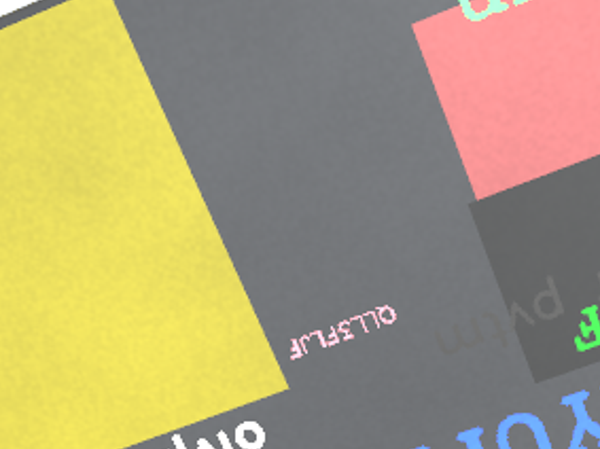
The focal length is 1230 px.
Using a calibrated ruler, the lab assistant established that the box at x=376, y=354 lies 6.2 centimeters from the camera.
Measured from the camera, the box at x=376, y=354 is 6.2 centimeters away.
